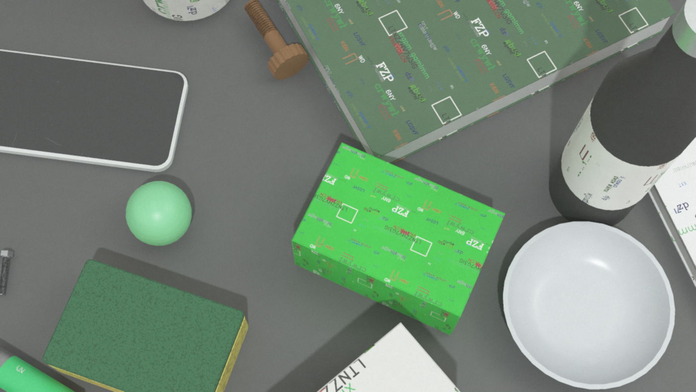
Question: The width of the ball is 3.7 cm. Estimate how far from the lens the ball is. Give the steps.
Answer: Physical size ~ 3.7 cm (your figure)
Edge pixels: (126, 213), (191, 213)
Size in pixels = 191 - 126 = 65 px
Focal length ~ 950 px
Distance from the camera = focal length * physical size / size in pixels = 950 * 3.7 / 65 = 54.1 cm
